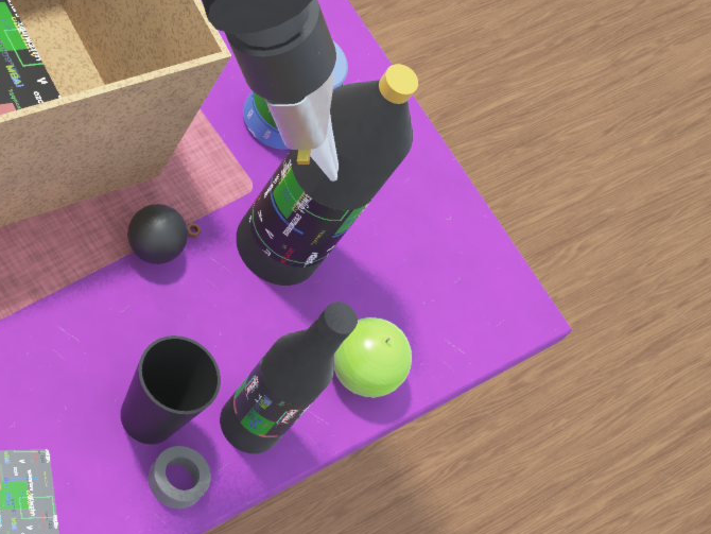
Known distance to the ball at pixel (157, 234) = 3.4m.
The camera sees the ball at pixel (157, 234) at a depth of 3.4m.
